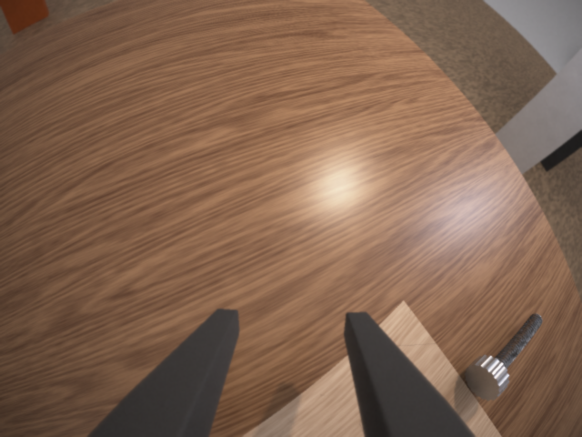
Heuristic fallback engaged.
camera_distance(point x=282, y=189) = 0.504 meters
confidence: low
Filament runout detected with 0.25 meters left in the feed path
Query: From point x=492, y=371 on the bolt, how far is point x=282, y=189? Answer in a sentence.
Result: The straight-line distance between point x=492, y=371 on the bolt and point x=282, y=189 is 0.162 meters.
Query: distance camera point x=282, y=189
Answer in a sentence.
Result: The camera is separated from point x=282, y=189 by 0.165 meters.
